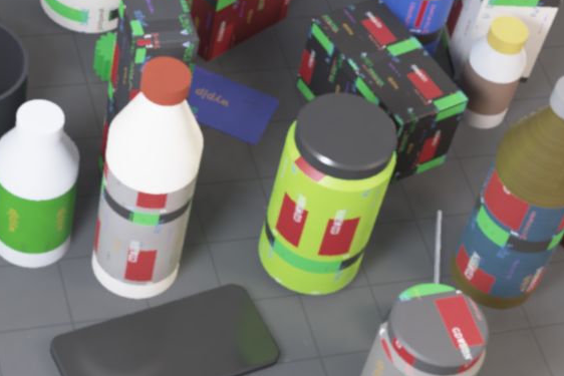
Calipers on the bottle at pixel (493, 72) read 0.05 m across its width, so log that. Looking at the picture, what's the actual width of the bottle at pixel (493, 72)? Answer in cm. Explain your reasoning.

Actual span ≈ 5.0 cm, as given
No estimate is needed, so the answer is 5.0 cm.
